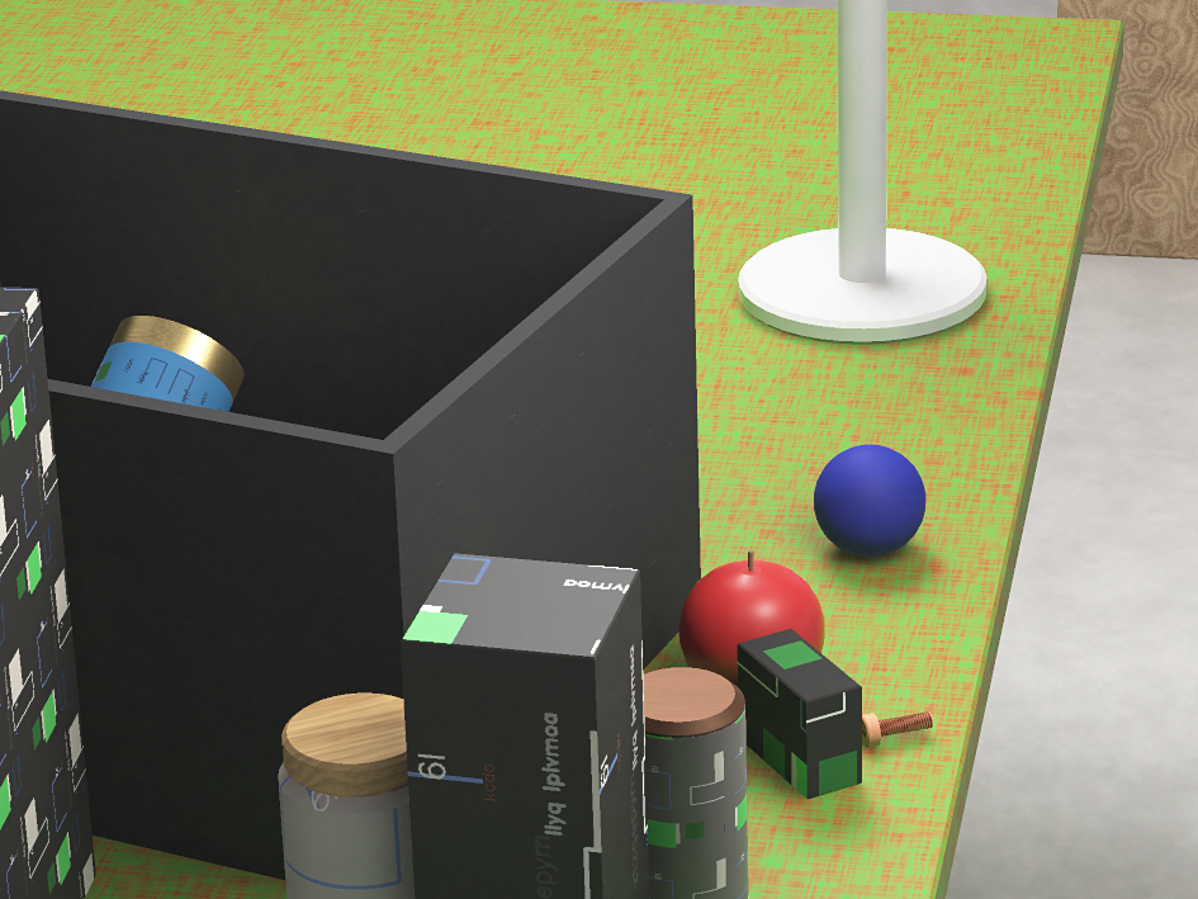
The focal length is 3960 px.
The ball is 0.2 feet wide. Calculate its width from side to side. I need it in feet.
0.2 feet
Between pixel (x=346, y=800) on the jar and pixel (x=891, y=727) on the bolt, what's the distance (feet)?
roughly 1.3 feet
